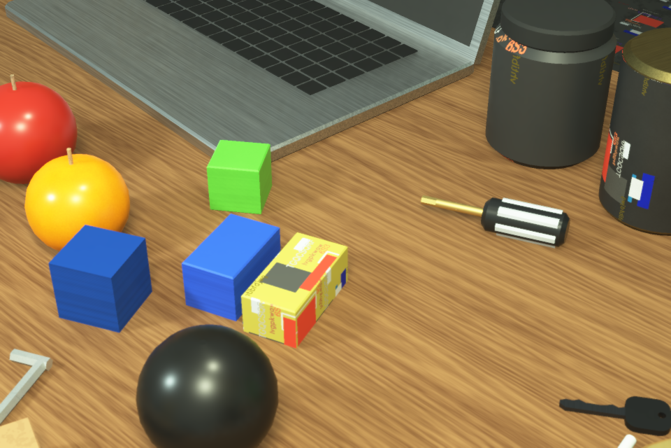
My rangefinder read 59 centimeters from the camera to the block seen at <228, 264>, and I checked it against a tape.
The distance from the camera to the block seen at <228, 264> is 59 centimeters.
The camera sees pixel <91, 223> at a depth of 62 centimeters.
